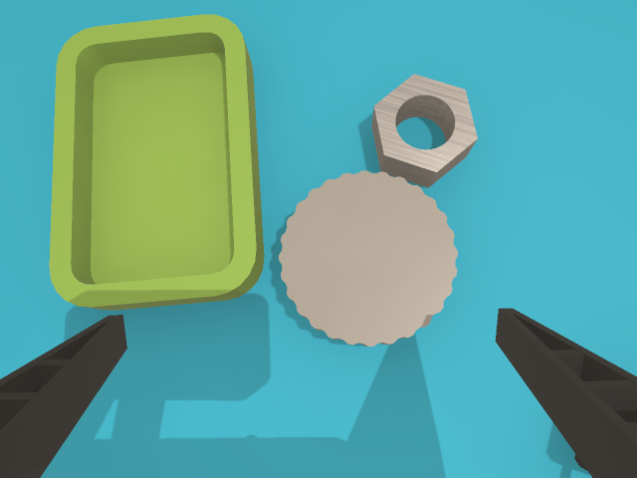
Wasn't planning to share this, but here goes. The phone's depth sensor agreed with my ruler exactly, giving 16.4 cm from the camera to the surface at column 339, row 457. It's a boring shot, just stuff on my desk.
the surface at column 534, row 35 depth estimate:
19.2 cm
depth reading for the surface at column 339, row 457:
16.4 cm
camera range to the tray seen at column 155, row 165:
18.6 cm
